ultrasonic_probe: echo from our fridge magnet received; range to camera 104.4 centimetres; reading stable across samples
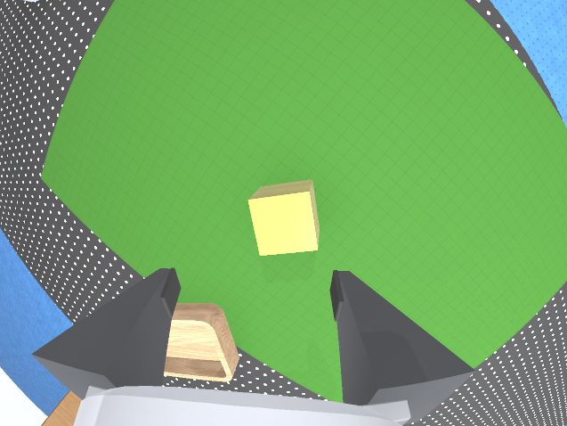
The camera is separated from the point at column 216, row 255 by 24.8 centimetres.
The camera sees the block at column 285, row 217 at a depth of 18.6 centimetres.
